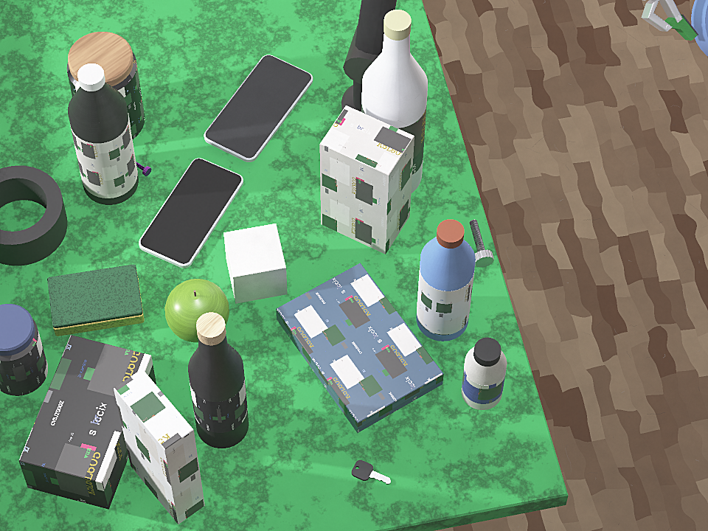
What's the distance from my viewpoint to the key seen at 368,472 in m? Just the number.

2.11

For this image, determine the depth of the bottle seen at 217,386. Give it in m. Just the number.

2

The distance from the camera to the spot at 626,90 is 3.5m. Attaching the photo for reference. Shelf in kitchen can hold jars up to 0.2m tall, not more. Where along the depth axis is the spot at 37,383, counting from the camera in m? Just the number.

2.15

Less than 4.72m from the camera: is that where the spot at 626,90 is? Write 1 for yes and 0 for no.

1

